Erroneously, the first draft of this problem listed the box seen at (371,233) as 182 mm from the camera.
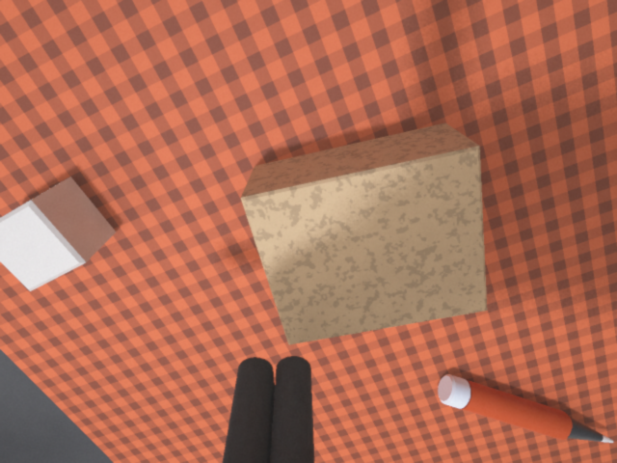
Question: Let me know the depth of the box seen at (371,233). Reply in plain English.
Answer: The scene depth at the box seen at (371,233) is 121 mm.

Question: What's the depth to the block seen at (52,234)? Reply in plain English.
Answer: The camera sees the block seen at (52,234) at a depth of 130 mm.

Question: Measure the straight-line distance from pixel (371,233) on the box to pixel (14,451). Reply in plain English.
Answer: Measured point to point, pixel (371,233) on the box and pixel (14,451) are 235 mm apart.

